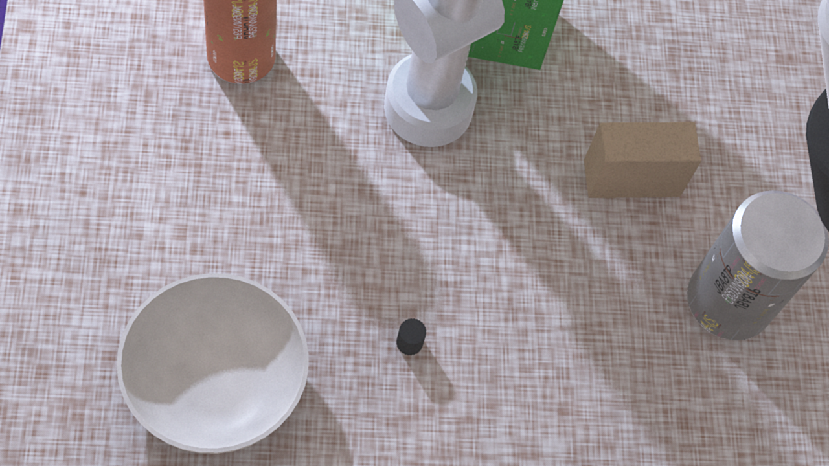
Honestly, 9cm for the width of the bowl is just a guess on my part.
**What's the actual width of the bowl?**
12.7cm.

